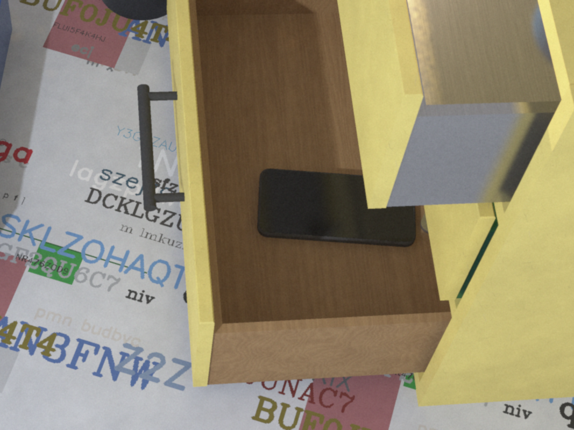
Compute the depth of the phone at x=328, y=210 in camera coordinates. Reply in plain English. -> The depth at the phone at x=328, y=210 is 1194 millimeters.
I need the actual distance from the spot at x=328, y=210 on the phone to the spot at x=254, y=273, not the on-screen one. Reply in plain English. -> Between the spot at x=328, y=210 on the phone and the spot at x=254, y=273, the distance is 93 millimeters.
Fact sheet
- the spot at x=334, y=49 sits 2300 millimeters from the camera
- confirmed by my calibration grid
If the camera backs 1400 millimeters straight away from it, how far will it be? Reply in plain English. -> That would be 3700 millimeters.
